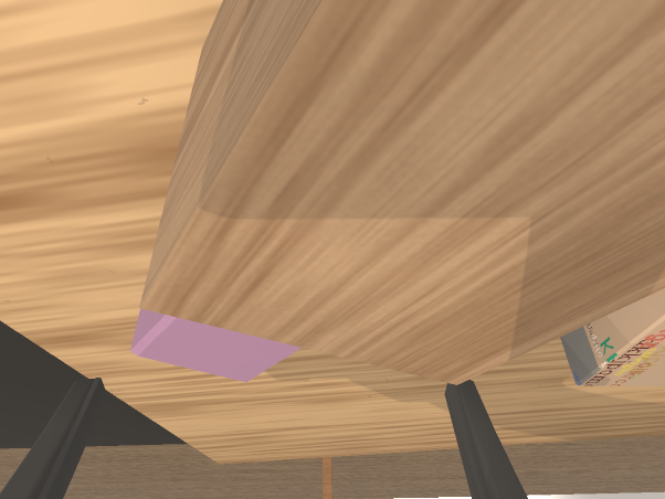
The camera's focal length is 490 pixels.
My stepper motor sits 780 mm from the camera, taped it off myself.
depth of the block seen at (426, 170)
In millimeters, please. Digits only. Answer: 41
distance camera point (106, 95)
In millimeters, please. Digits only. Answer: 99
